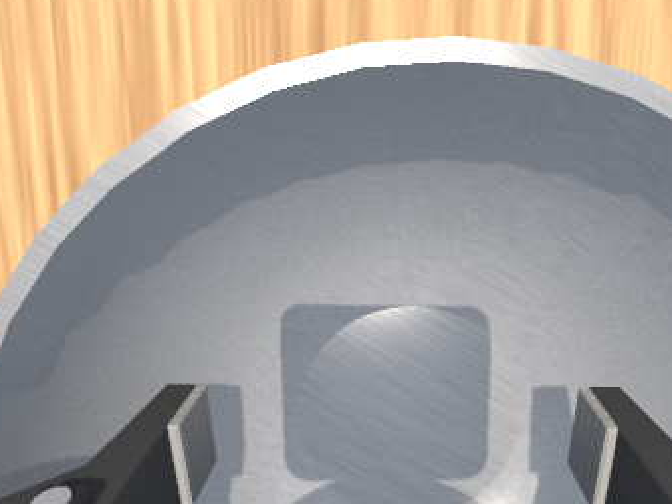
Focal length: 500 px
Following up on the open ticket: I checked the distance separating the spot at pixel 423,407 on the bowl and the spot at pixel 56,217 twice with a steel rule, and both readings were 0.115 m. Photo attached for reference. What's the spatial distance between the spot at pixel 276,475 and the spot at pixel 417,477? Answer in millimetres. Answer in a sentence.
A string stretched from the spot at pixel 276,475 to the spot at pixel 417,477 would measure 47 millimetres.
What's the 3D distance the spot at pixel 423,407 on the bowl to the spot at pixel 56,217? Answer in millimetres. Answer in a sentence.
A string stretched from the spot at pixel 423,407 on the bowl to the spot at pixel 56,217 would measure 115 millimetres.
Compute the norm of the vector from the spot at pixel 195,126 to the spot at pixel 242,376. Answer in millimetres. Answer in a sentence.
Measured in 3D, the distance from the spot at pixel 195,126 to the spot at pixel 242,376 is 88 millimetres.
